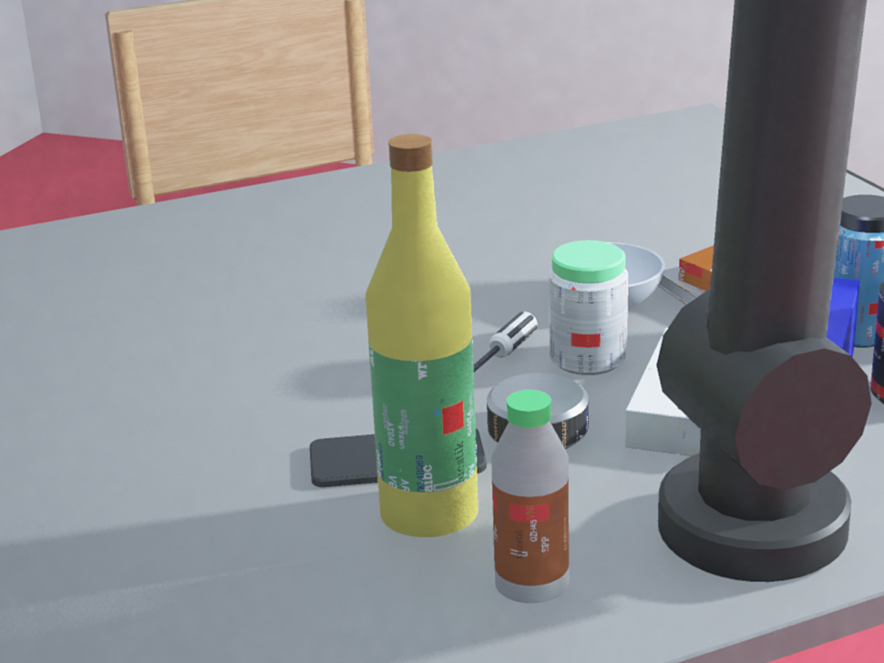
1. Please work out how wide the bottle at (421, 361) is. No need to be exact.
7 centimeters
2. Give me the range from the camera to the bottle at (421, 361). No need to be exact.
113 centimeters
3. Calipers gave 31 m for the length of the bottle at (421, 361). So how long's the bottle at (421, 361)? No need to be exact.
It looks closer to 31 centimeters, so I'd double-check that 31 m.
